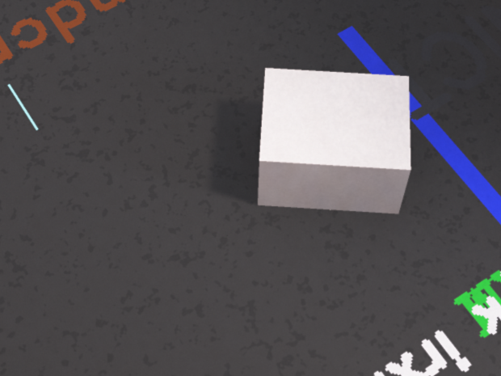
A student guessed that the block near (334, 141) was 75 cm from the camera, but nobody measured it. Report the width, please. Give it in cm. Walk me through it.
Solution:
Depth ≈ 28.6 cm
Endpoints: (261, 136), (410, 145)
Apparent size = √((410 − 261)² + (145 − 136)²) = 149 px
Focal length ≈ 1110 px
Actual size = depth × apparent size / focal length = 28.6 × 149 / 1110 = 3.8 cm
